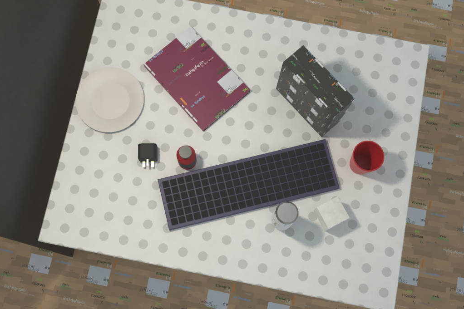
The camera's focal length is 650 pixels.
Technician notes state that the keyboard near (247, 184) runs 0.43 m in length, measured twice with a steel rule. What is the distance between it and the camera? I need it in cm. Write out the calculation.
Actual size = 43.0 cm (from the question)
Edges: (163, 205), (332, 163)
Size in pixels = √((332 - 163)² + (205 - 163)²) = 174 px
Depth = focal length · actual size / size in pixels = 650 · 43.0 / 174 = 160.6 cm
